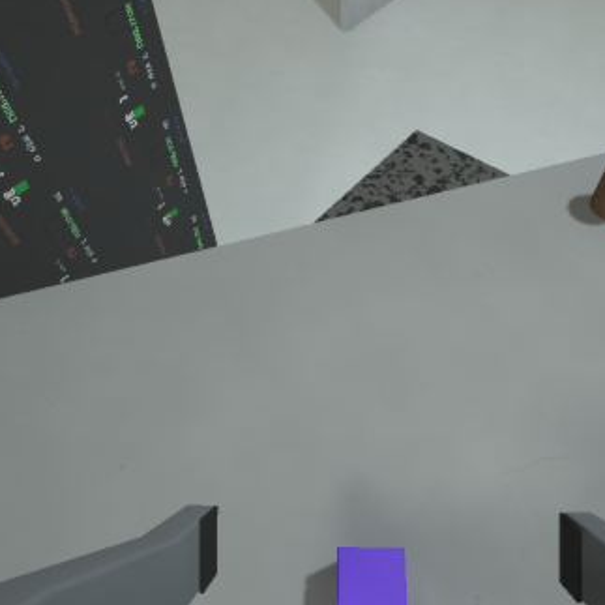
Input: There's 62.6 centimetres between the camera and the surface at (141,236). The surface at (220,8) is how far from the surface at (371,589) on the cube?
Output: About 185.4 centimetres.
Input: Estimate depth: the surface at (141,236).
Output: 62.6 centimetres.
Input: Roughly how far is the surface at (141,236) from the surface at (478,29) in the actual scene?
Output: About 141.3 centimetres.
